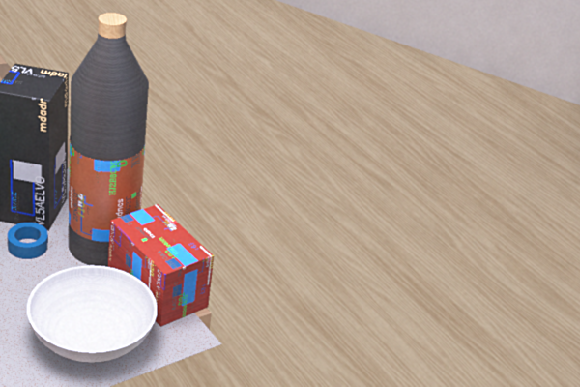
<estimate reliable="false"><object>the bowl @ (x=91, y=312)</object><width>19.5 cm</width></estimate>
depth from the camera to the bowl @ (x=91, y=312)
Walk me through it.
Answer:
Actual span ~ 14.1 cm
Edge pixels: (27, 313), (156, 313)
Apparent span = 156 - 27 = 129 px
Focal length ~ 1050 px
Distance from the camera = focal length * actual span / apparent span = 1050 * 14.1 / 129 = 114.8 cm
